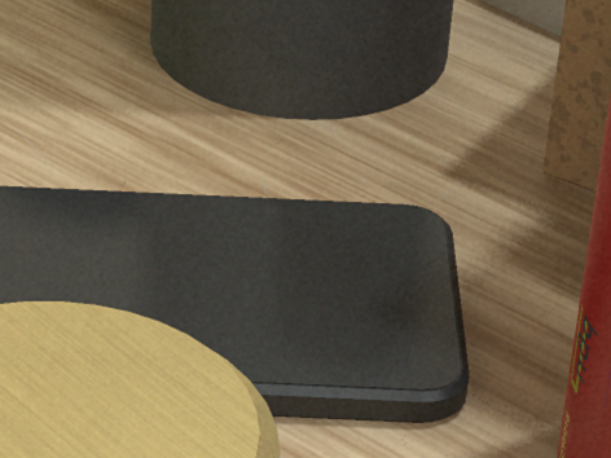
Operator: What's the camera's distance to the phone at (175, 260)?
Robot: 22 inches
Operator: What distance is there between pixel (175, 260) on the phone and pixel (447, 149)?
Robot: 3.6 inches
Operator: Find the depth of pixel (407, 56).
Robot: 24.8 inches
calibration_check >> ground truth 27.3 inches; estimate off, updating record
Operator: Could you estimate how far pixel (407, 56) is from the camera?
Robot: 27.3 inches
